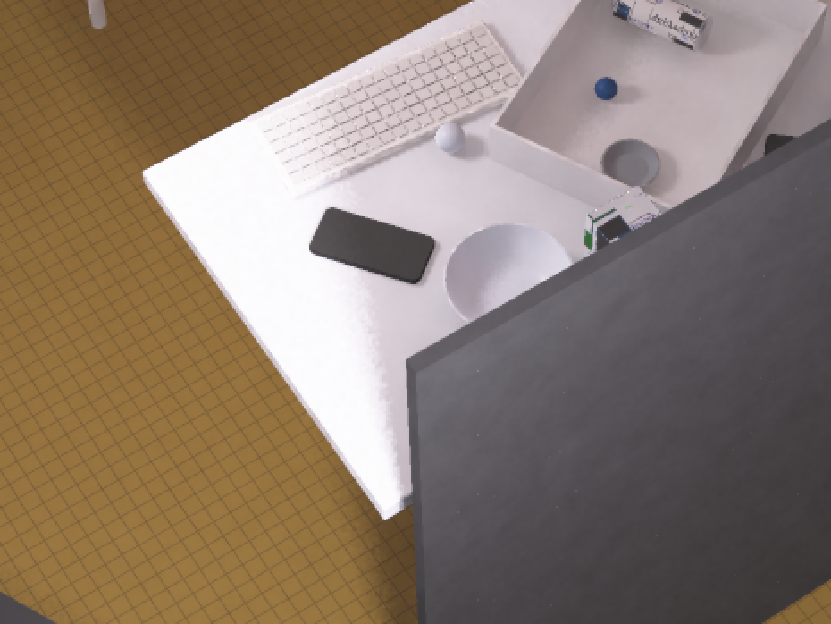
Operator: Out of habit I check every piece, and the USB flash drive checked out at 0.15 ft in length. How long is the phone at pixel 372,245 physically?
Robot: Around 0.5 ft, longest side.
